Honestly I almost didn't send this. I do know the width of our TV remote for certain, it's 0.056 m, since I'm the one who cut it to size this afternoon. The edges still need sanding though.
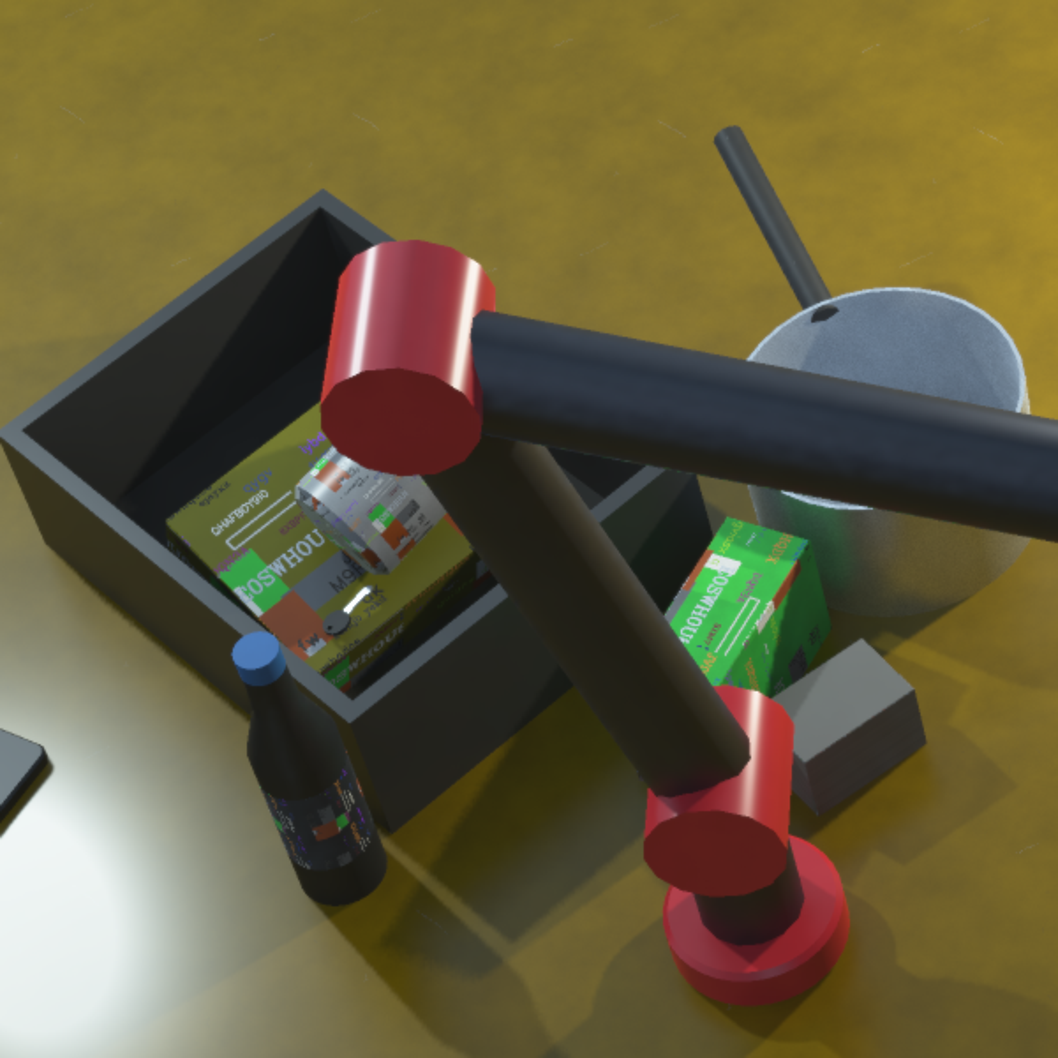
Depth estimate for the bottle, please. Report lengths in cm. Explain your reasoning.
Physical size ≈ 5.7 cm
Edge pixels: (260, 784), (344, 751)
Size in pixels = √((344 - 260)² + (784 - 751)²) = 90 px
Focal length ≈ 4490 px
Distance from the camera = focal length · physical size / size in pixels = 4490 · 5.7 / 90 = 284.4 cm
